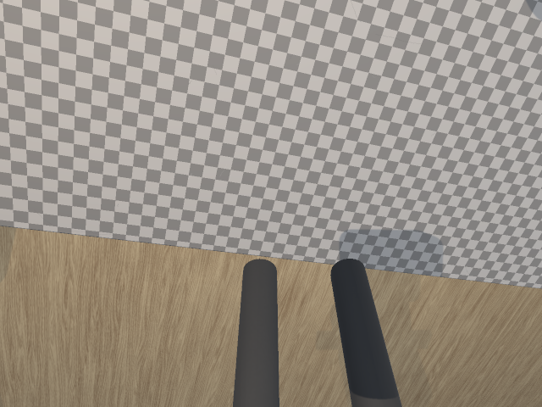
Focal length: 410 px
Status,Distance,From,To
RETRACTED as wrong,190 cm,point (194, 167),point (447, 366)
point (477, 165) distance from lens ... 32.1 cm
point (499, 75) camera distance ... 28.7 cm
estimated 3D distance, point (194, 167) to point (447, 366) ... 162.7 cm
